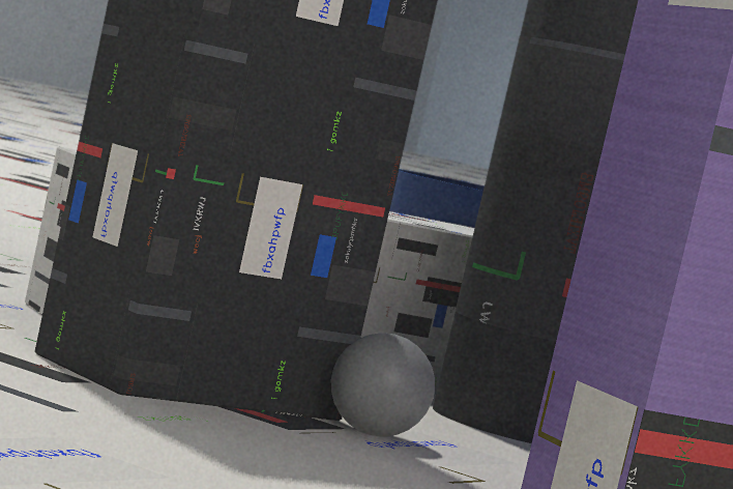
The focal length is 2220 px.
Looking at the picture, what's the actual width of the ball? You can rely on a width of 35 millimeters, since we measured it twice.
35 millimeters
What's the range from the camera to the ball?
757 millimeters
